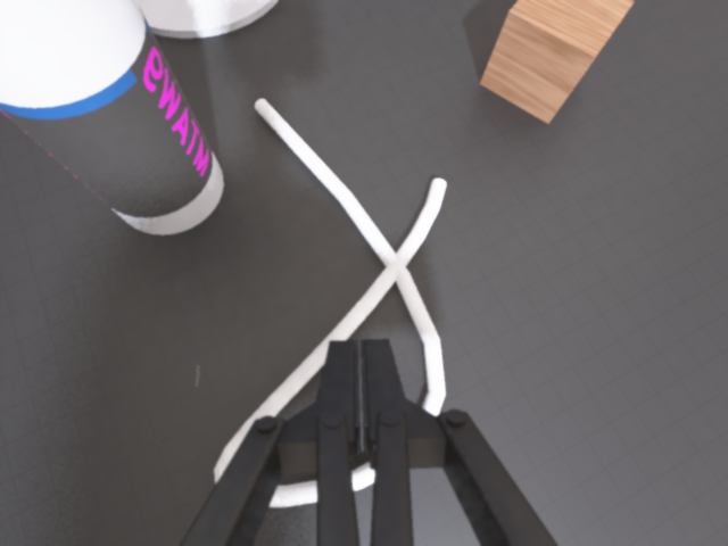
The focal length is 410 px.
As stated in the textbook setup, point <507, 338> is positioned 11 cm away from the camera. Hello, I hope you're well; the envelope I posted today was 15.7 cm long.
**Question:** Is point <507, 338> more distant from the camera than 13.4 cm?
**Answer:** no

